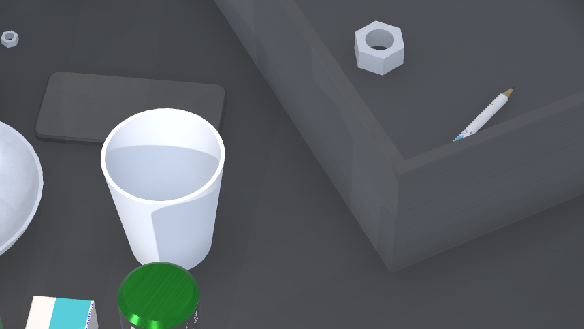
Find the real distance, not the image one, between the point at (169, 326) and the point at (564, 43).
I'd say 49.9 cm.
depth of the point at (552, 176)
117.9 cm or so.
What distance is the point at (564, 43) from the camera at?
Approximately 132 cm.
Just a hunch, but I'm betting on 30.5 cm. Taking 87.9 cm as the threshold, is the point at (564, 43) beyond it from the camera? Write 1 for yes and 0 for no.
1
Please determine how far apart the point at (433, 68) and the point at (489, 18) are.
About 7.9 cm, straight-line.
